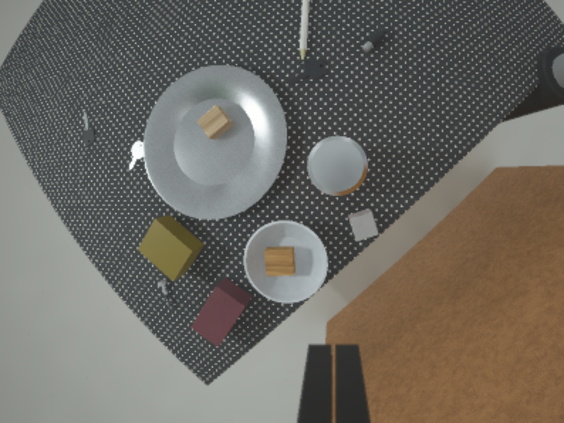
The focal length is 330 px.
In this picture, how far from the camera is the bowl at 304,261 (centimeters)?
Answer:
42.3
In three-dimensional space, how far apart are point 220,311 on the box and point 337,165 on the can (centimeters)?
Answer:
25.3
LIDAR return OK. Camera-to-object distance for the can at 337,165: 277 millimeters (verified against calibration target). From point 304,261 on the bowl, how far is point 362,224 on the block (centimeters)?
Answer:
9.6
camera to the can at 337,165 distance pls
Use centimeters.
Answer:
27.7
